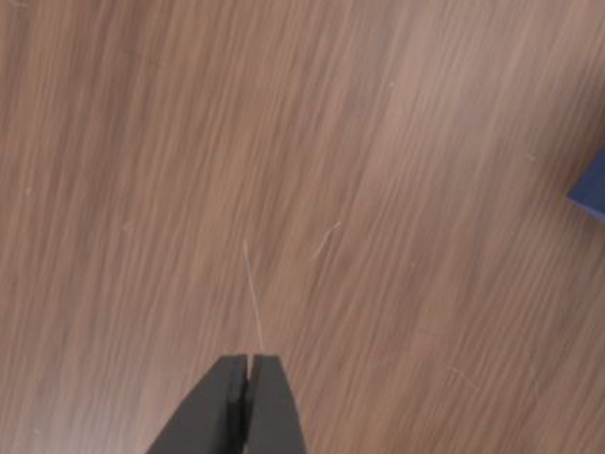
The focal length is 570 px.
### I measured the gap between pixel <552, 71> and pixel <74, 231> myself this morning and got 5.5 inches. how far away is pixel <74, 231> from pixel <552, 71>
5.5 inches

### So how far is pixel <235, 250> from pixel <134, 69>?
2.2 inches

